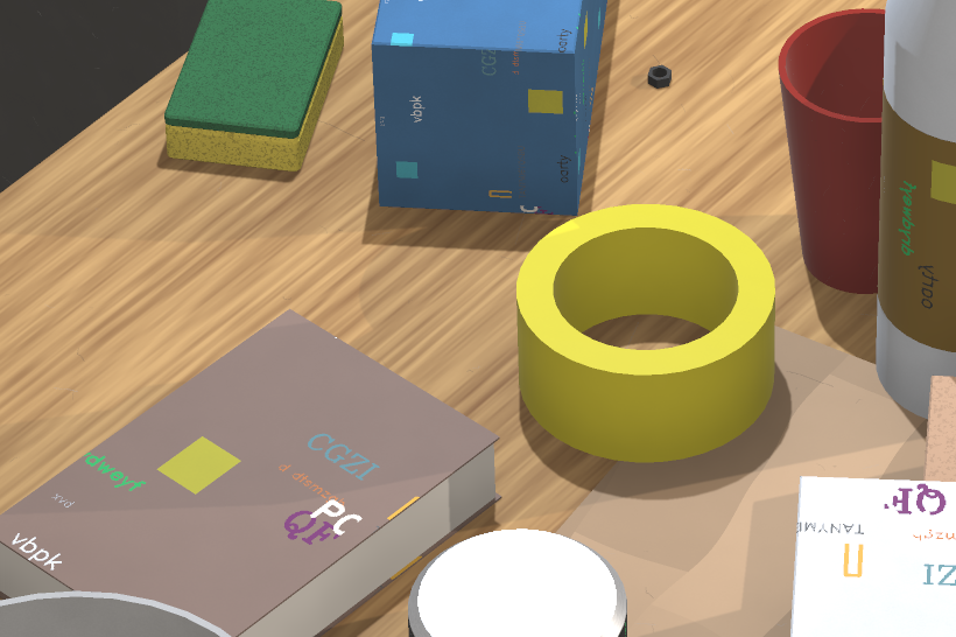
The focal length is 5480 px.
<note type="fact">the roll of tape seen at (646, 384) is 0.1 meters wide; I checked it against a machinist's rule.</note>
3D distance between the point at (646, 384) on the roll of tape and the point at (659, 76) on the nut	0.24 meters
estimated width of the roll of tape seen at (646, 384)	0.1 meters
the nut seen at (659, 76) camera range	2.32 meters
